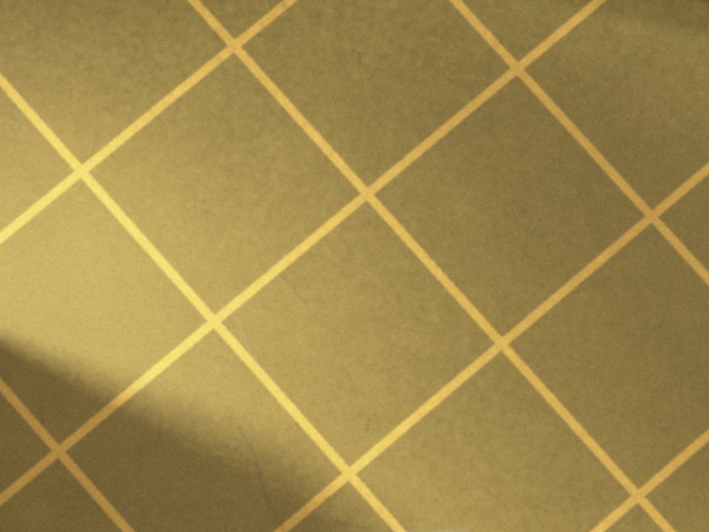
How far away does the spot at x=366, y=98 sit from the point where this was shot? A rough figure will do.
approximately 1.3 metres
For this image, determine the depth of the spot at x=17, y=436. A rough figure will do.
approximately 1.3 metres
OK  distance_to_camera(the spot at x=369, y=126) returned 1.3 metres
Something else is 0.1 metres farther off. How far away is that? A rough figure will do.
1.4 metres
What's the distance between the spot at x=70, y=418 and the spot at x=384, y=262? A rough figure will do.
approximately 0.1 metres
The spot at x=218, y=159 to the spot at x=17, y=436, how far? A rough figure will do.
approximately 0.1 metres
